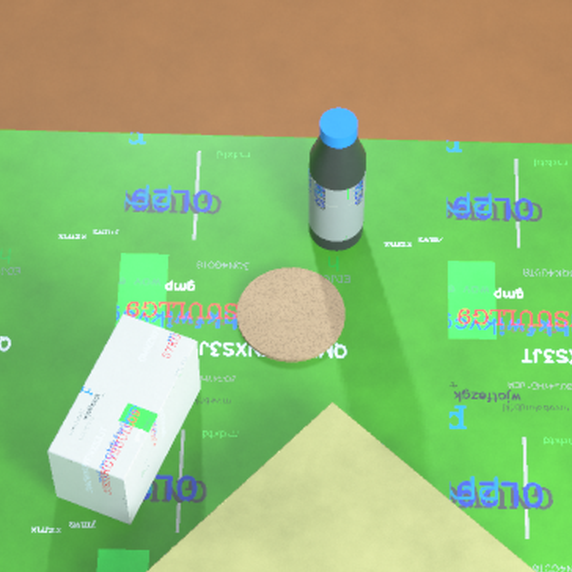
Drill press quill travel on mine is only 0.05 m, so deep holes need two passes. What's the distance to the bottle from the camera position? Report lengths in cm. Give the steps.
Real size ≈ 4.4 cm
Edge pixels: (310, 178), (365, 180)
Apparent size = sqrt((365 - 310)^2 + (180 - 178)^2) = 55 px
Focal length ≈ 2230 px
Depth = focal length * real size / apparent size = 2230 * 4.4 / 55 = 178.4 cm
